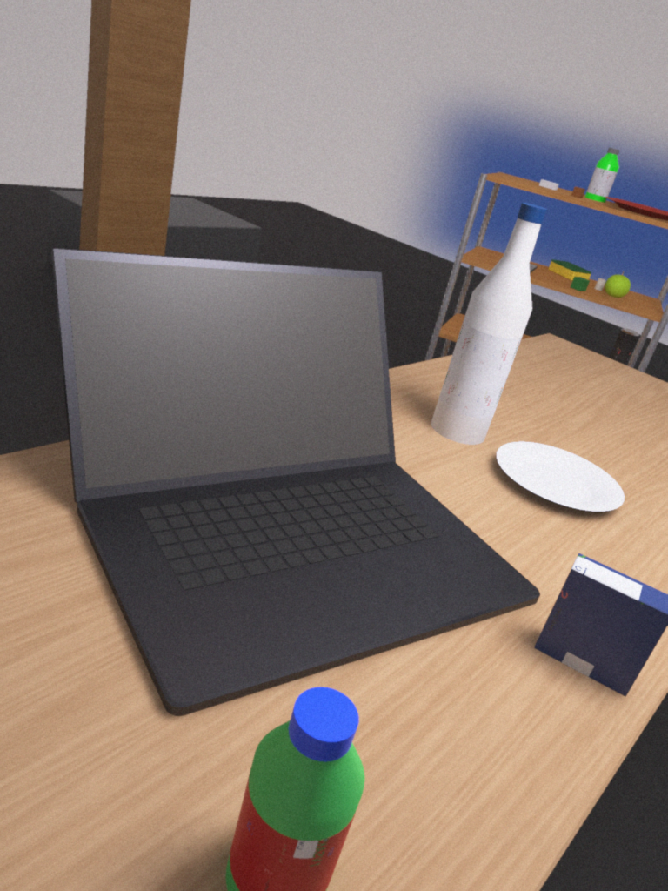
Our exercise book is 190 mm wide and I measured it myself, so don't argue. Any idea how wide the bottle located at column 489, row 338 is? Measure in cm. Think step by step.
Distance from the camera ≈ 84.7 cm
Edges: (466, 313), (522, 332)
Span in pixels = √((522 − 466)² + (332 − 313)²) = 59 px
Focal length ≈ 680 px
Physical span = distance from the camera × span in pixels / focal length = 84.7 × 59 / 680 = 7.3 cm
